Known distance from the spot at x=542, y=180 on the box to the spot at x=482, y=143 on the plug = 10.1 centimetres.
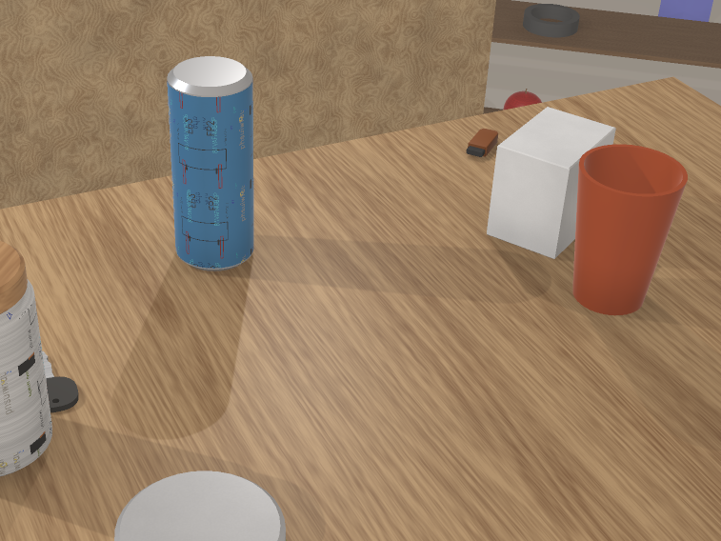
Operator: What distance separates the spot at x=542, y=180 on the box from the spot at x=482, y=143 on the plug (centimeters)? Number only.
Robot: 10.1
